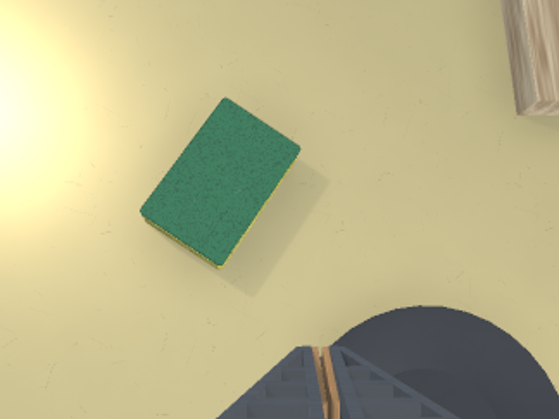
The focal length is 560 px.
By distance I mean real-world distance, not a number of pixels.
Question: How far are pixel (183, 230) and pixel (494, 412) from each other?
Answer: roughly 24.6 cm

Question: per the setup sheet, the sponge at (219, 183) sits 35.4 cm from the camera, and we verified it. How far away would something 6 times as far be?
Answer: That would be 212.4 cm.

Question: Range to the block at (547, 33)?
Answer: 41 cm.

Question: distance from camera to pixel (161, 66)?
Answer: 39.9 cm.

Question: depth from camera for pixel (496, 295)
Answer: Depth: 39 cm.

